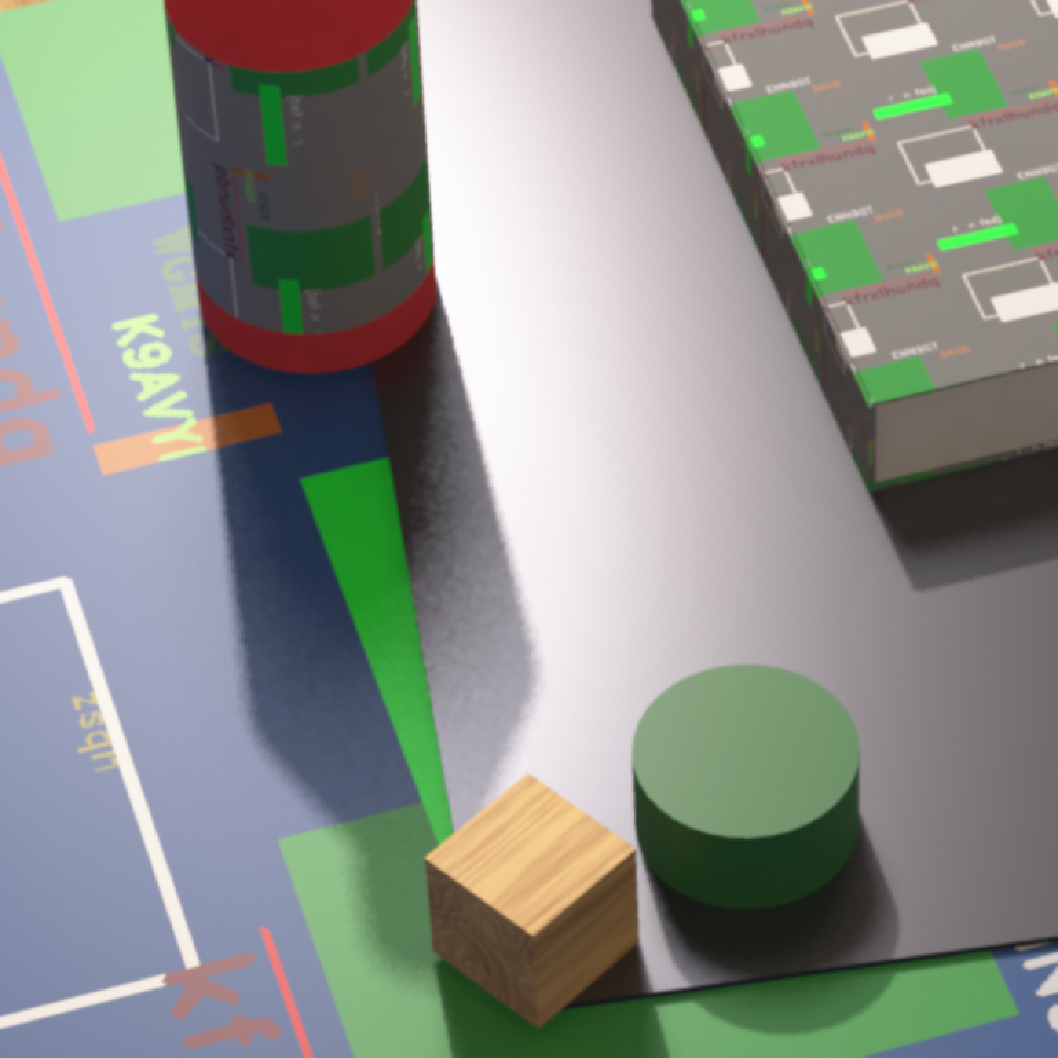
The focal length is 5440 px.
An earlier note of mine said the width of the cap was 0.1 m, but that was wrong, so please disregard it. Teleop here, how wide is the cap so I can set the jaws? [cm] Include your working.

Distance ≈ 133.4 cm
Opposite edges: (633, 786), (859, 786)
Span in pixels = 859 − 633 = 226 px
Actual span = distance × span in pixels ÷ focal length = 133.4 × 226 ÷ 5440 = 5.5 cm
